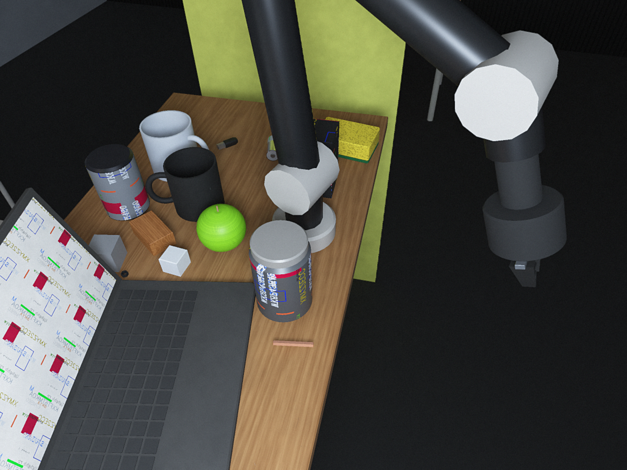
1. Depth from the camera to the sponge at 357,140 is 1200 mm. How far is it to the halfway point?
It works out to 600 mm.
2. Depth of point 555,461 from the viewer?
The distance between the lens and point 555,461 is 1672 mm.
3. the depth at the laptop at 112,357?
The camera is separated from the laptop at 112,357 by 819 mm.
